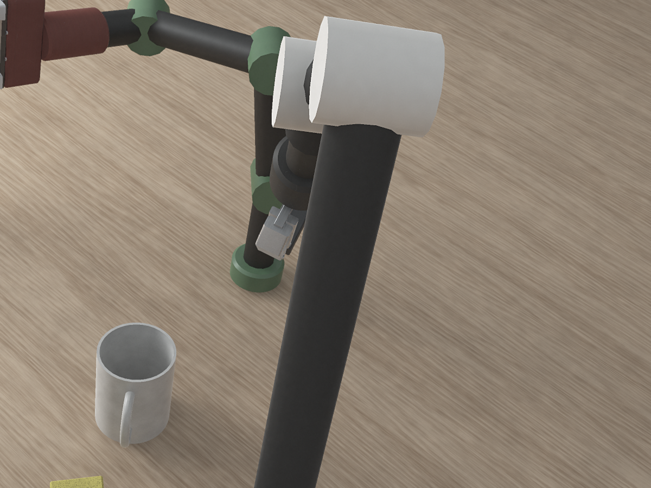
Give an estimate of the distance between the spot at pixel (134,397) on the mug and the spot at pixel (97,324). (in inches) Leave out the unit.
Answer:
8.5
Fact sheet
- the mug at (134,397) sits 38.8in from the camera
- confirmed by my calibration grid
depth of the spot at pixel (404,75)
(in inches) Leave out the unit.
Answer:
22.1
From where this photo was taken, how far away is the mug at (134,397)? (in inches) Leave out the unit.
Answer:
38.8
